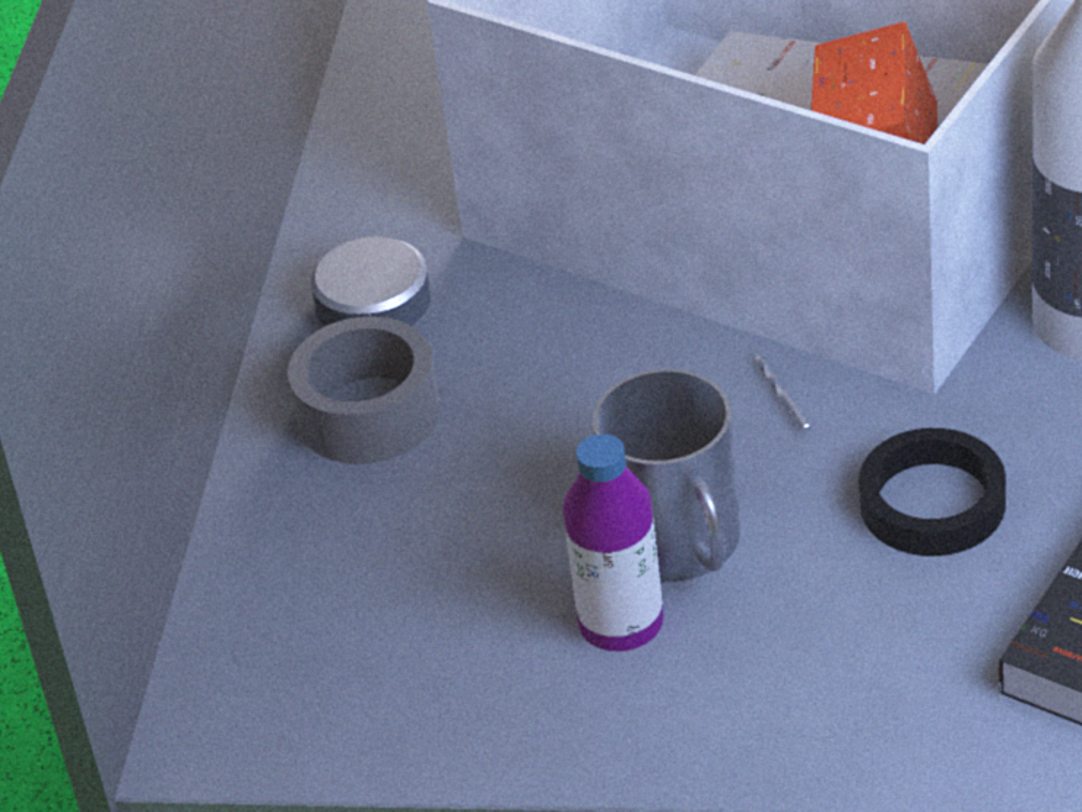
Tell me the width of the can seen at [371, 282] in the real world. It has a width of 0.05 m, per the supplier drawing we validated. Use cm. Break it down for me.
True size = 5.0 cm (from the question)
There's nothing to calculate: the width is 5.0 cm.
